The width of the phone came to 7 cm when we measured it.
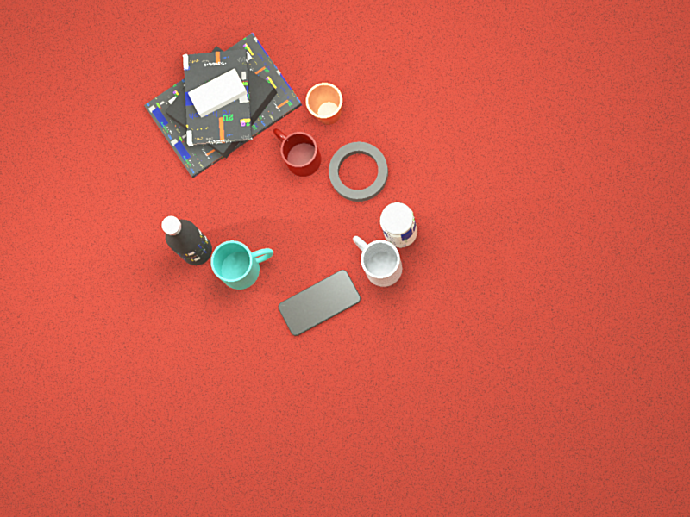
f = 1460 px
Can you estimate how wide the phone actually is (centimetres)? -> 7 cm
